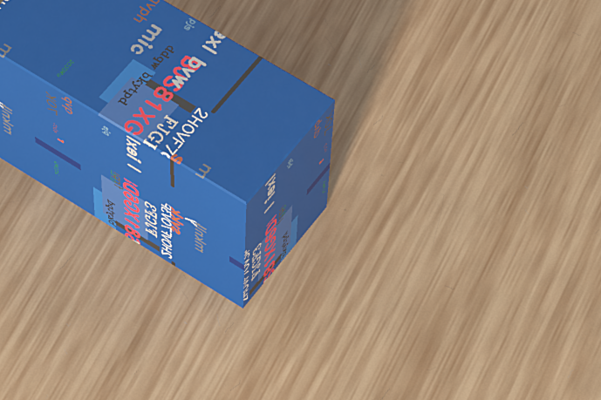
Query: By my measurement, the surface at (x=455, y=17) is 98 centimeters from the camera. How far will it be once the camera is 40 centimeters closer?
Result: It works out to 58 centimeters.
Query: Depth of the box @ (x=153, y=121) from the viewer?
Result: The depth is 87 centimeters.
